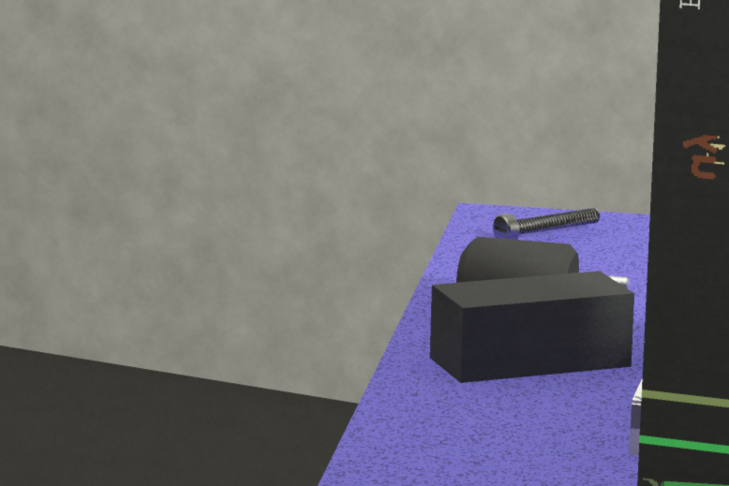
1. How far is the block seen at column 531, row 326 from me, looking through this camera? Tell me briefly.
It's 998 millimetres away.
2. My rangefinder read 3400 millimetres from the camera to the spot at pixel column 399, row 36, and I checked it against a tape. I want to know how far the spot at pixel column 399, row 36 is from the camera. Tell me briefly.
The depth is 3400 millimetres.
